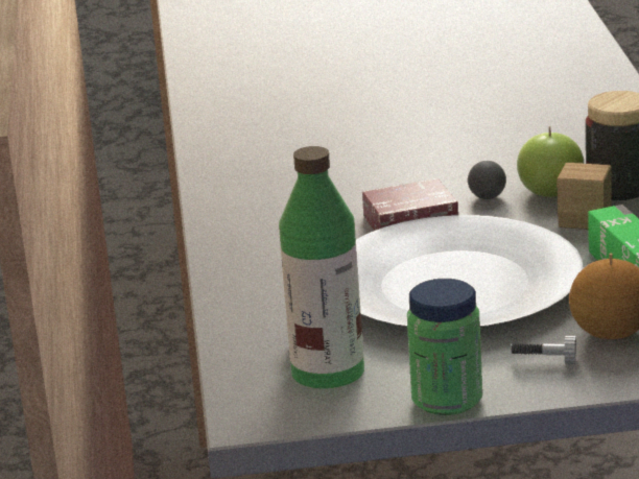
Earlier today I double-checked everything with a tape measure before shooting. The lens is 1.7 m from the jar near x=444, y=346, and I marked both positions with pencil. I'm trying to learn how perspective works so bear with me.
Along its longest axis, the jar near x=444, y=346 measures 0.11 m.
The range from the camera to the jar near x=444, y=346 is 1.7 m.
